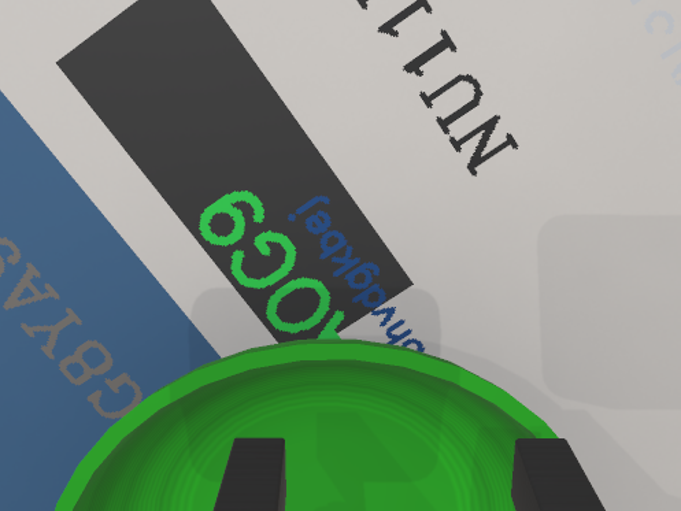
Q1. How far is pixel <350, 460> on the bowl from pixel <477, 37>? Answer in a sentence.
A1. Between pixel <350, 460> on the bowl and pixel <477, 37>, the distance is 8.8 cm.

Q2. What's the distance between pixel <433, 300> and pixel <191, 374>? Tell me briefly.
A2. As the crow flies, pixel <433, 300> to pixel <191, 374> is 5.3 cm.

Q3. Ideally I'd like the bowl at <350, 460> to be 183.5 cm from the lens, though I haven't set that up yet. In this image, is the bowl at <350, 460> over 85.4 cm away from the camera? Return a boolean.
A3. False

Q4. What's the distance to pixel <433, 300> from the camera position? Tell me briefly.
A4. The camera depth at pixel <433, 300> is 17.4 cm.

